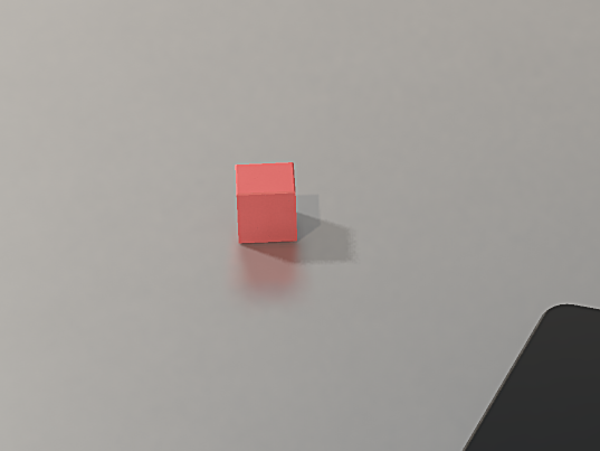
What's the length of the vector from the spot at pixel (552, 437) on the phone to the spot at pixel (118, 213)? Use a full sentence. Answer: The 3D distance between the spot at pixel (552, 437) on the phone and the spot at pixel (118, 213) comes to 0.25m.
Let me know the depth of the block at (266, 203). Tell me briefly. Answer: The camera is separated from the block at (266, 203) by 1.49m.
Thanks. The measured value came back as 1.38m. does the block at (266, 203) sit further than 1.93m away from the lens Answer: no
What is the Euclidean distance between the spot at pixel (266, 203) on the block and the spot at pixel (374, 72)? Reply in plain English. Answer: Straight-line distance, the spot at pixel (266, 203) on the block to the spot at pixel (374, 72): 0.14m.
